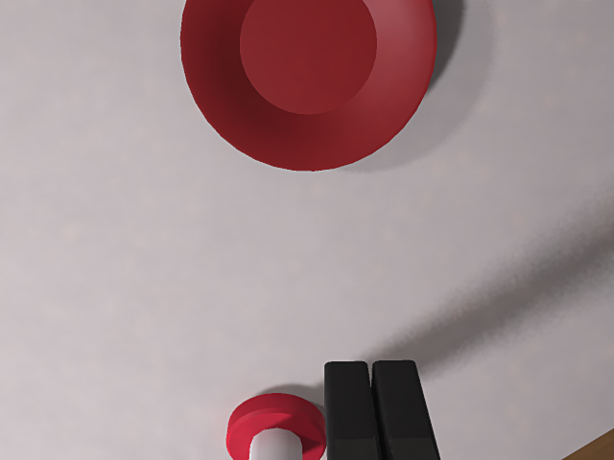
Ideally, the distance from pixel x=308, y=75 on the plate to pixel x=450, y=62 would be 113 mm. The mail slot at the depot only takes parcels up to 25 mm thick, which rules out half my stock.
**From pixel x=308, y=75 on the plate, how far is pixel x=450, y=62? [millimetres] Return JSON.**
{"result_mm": 90}

